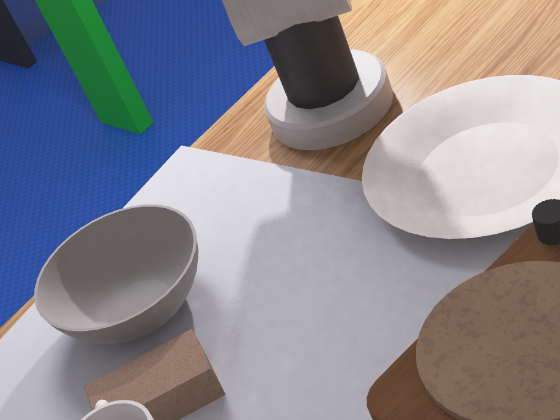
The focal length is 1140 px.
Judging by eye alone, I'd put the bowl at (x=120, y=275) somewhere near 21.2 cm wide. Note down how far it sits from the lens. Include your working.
True span ≈ 15.6 cm
Edge pixels: (41, 316), (196, 239)
Span in pixels = √((196 − 41)² + (316 − 239)²) = 173 px
Distance = focal length × true span / span in pixels = 1140 × 15.6 / 173 = 102.8 cm
